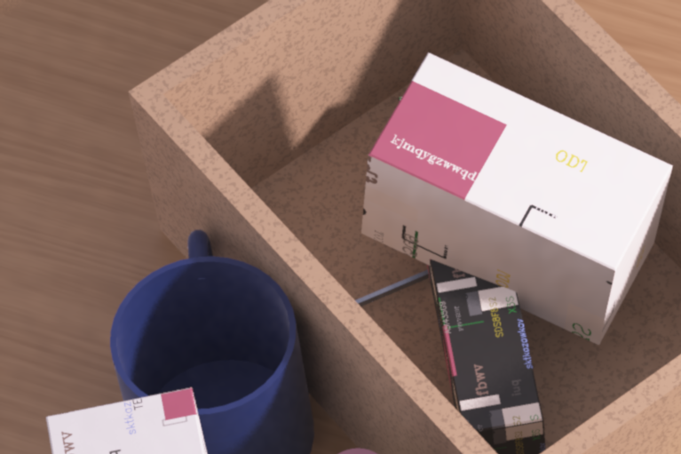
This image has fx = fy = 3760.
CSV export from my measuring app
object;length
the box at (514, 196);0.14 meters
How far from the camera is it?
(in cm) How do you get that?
Real size = 14.0 cm (as stated)
Endpoints: (380, 135), (644, 259)
Apparent size = √((644 - 380)² + (259 - 135)²) = 292 px
Distance from the camera = focal length × real size / apparent size = 3760 × 14.0 / 292 = 180.3 cm
